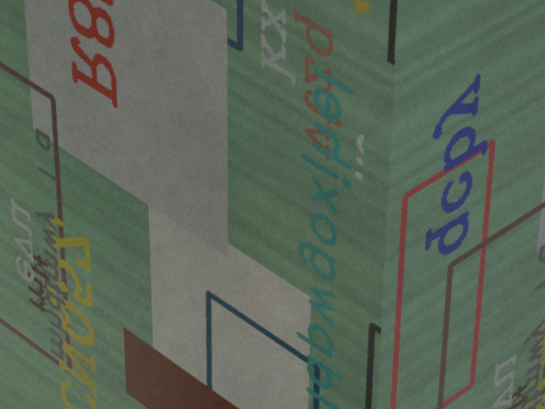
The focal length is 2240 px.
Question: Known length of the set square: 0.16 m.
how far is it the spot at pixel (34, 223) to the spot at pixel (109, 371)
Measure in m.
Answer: 0.027 m

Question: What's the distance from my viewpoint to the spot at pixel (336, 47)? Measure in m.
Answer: 0.282 m

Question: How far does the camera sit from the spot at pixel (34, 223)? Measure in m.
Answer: 0.359 m

